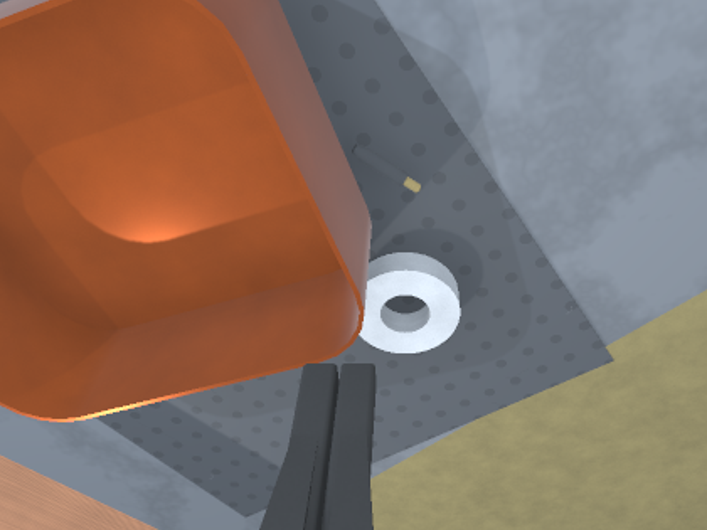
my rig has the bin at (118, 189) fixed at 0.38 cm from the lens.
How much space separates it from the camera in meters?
About 0.382 m, going by the photo. Is 0.38 cm a typo?

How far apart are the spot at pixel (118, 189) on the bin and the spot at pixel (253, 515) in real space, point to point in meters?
0.345 m

